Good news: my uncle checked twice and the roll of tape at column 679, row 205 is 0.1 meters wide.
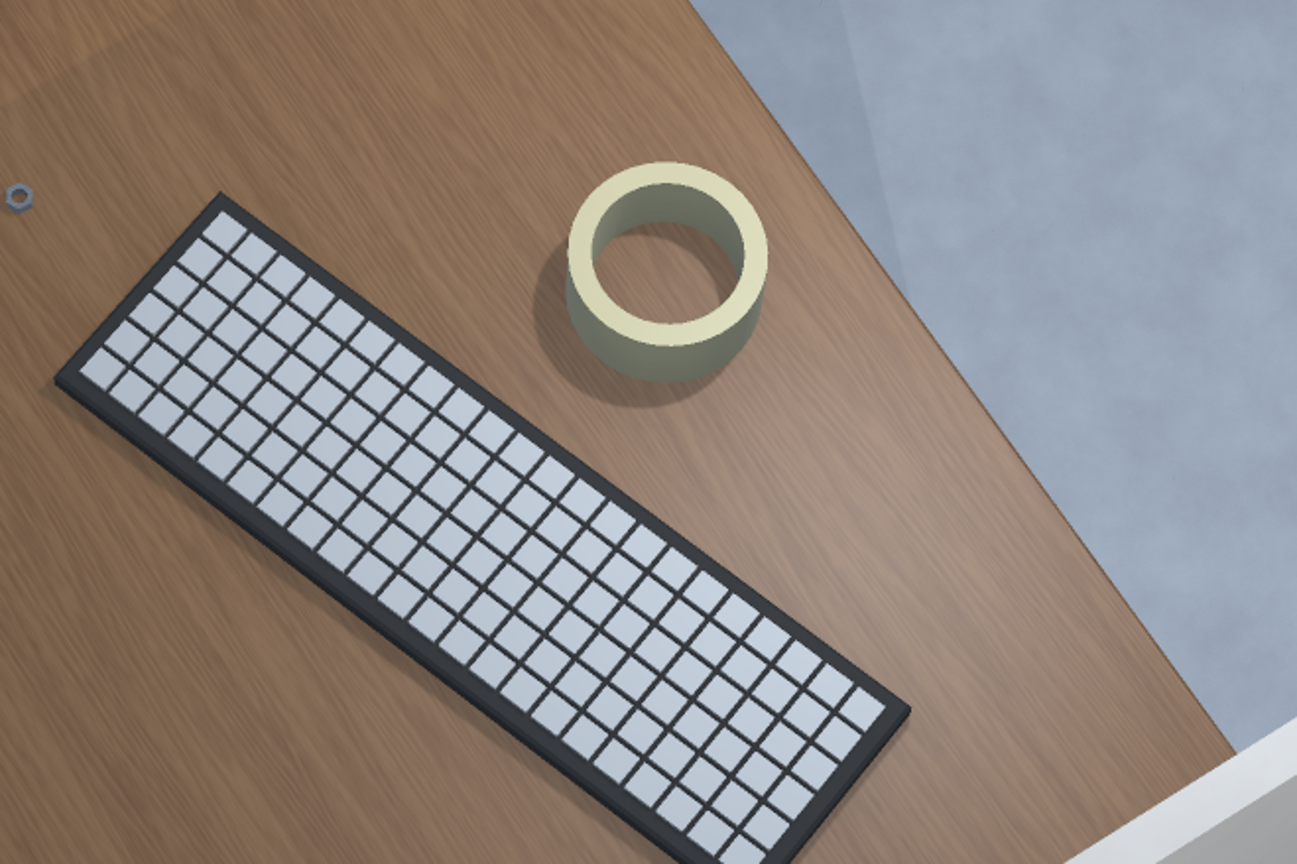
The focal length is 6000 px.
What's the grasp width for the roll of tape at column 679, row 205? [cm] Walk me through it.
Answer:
True size = 10.0 cm, as given
Answer: 10.0 cm
